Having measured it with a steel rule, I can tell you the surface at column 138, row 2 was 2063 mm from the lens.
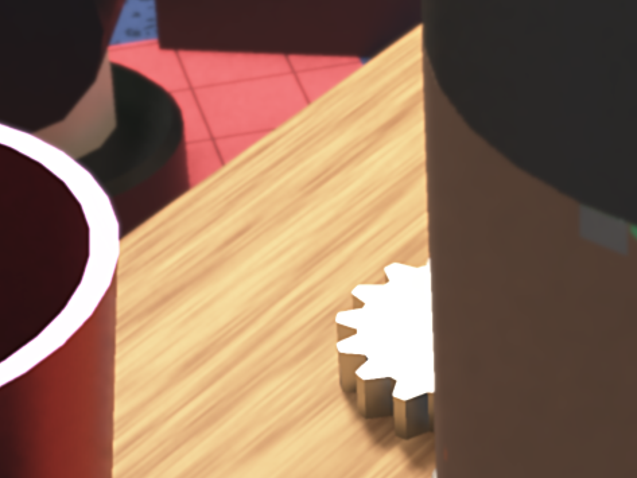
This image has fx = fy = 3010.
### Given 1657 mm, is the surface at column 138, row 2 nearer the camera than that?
No.

